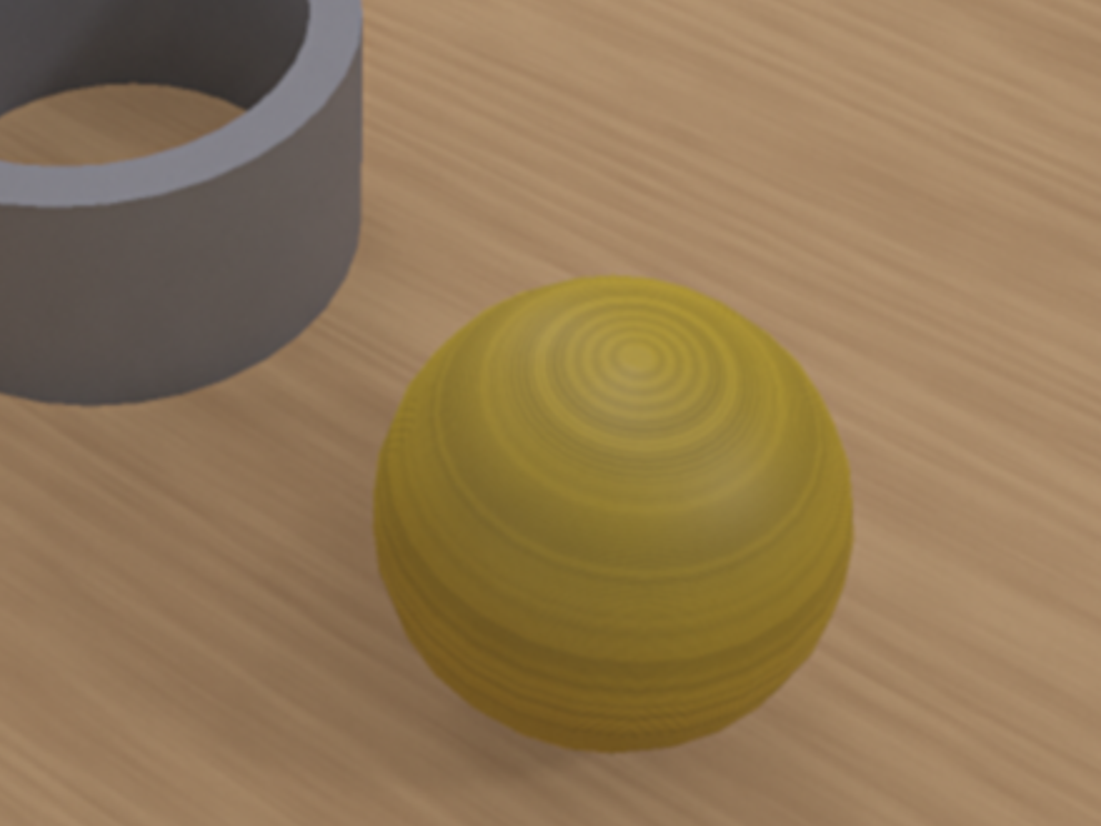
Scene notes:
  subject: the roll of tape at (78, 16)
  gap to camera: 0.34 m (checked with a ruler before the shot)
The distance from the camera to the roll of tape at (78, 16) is 0.34 m.
